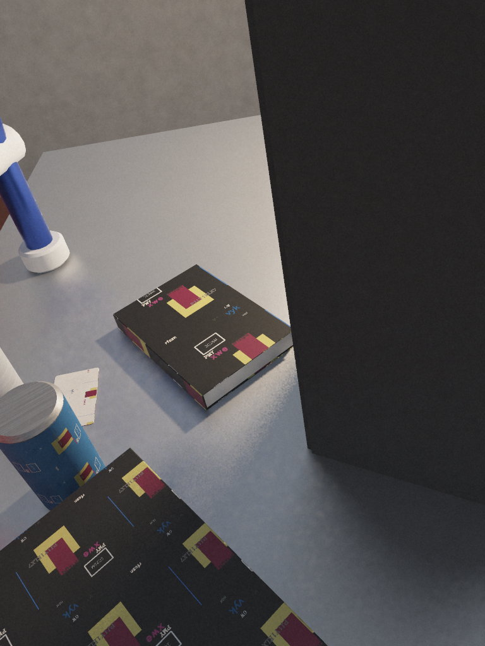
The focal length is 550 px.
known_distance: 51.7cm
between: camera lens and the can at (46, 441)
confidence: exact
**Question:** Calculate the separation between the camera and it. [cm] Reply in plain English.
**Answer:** The distance between the lens and the can at (46, 441) is 51.7 cm.

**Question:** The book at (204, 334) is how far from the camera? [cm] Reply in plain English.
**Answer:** The range from the camera to the book at (204, 334) is 73 cm.

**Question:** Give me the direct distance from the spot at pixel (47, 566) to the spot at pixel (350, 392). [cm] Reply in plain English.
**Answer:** Going straight from the spot at pixel (47, 566) to the spot at pixel (350, 392) covers 30.9 cm.

